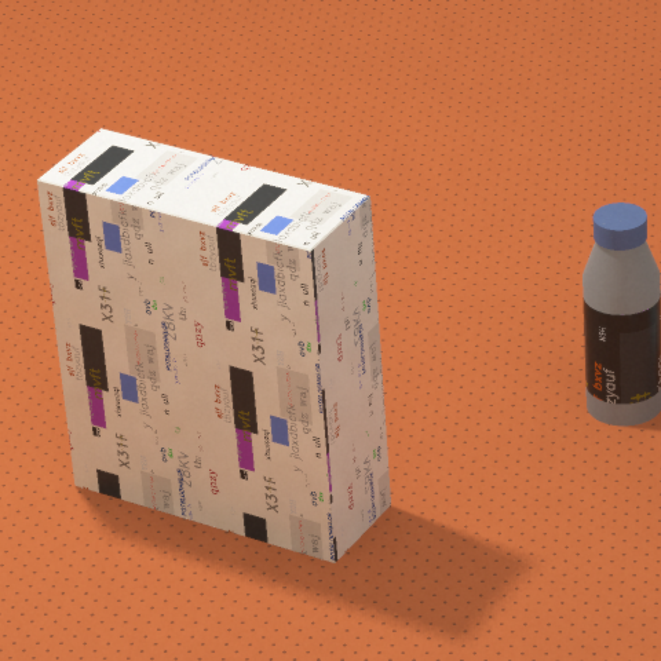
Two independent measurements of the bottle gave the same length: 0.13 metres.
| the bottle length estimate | 0.13 metres |
